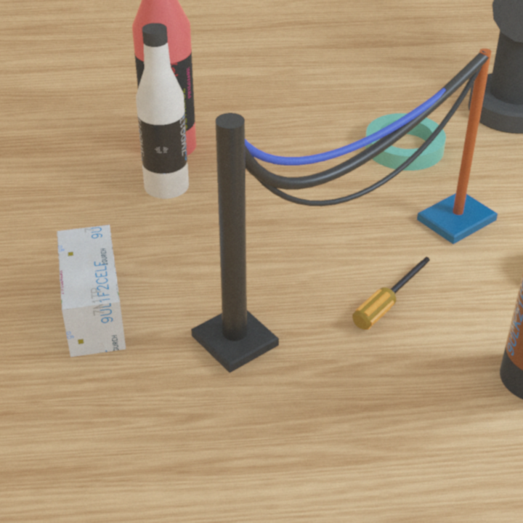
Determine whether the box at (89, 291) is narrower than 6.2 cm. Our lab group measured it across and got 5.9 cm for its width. Yes.
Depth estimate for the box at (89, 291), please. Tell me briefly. Depth: 101.3 cm.
